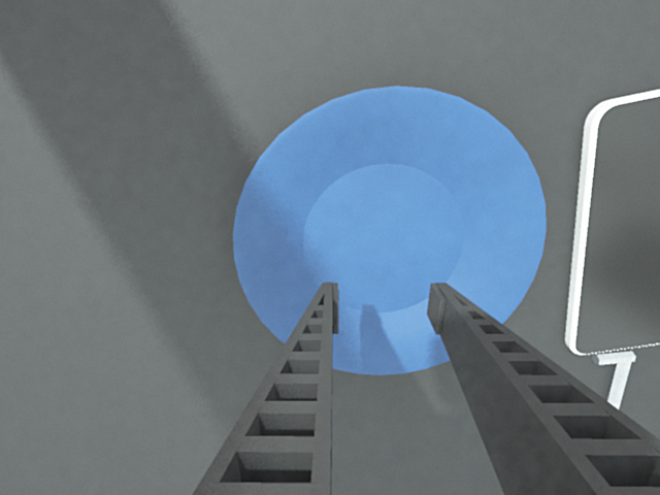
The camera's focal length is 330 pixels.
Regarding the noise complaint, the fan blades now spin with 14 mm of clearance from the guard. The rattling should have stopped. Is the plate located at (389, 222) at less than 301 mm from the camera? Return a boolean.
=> true
